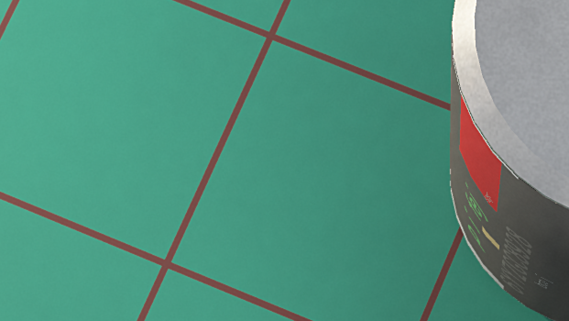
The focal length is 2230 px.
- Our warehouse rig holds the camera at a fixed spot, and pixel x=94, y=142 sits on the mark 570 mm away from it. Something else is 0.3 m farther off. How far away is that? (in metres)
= 0.87
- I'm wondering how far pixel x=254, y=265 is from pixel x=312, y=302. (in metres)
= 0.017
